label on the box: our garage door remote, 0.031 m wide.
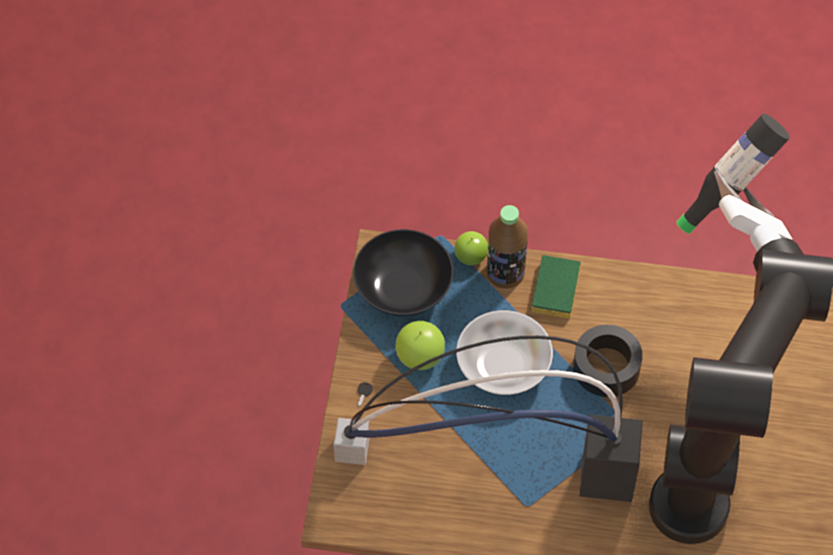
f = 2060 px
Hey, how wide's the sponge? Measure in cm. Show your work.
Distance from the camera ≈ 357.6 cm
Opposite edges: (536, 282), (575, 290)
Size in the image = sqrt((575 - 536)^2 + (290 - 282)^2) = 40 px
Physical size = distance from the camera * size in the image / focal length = 357.6 * 40 / 2060 = 6.9 cm
